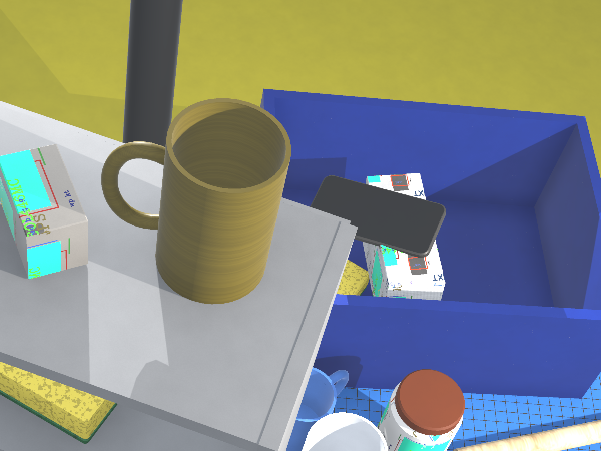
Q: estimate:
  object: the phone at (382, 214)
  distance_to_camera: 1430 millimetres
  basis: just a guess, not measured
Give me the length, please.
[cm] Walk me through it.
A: Distance from the camera ≈ 130.4 cm
Edge pixels: (314, 197), (437, 233)
Span in the image = √((437 - 314)² + (233 - 197)²) = 128 px
Focal length ≈ 1140 px
Actual span = distance from the camera · span in the image / focal length = 130.4 · 128 / 1140 = 14.6 cm
